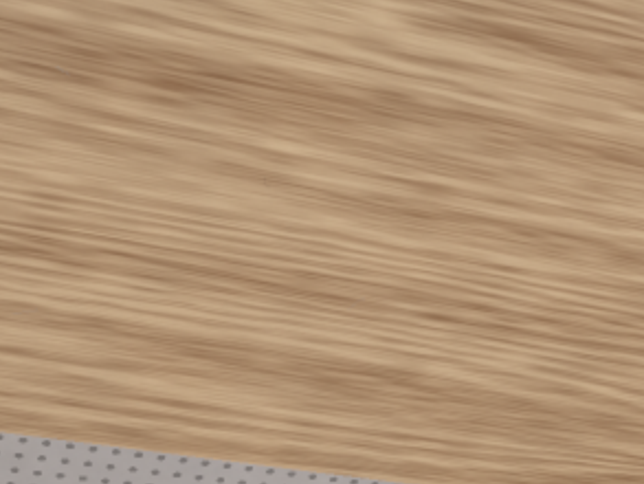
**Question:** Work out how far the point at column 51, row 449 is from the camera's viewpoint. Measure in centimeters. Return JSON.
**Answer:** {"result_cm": 162.7}

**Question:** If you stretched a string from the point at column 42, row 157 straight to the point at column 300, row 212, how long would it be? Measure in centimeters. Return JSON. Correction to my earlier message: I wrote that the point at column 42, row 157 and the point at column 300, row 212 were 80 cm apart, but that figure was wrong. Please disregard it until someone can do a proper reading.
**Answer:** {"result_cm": 11.4}

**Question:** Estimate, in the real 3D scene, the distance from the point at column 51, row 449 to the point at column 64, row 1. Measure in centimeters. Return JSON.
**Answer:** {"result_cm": 143.6}

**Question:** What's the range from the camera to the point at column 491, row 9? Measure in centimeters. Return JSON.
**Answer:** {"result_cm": 36.5}

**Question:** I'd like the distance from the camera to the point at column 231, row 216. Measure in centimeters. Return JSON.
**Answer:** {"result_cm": 40.3}

